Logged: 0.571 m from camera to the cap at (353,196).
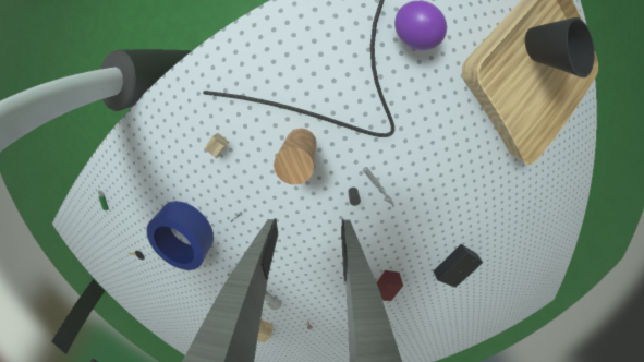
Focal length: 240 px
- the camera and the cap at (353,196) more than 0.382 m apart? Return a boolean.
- true
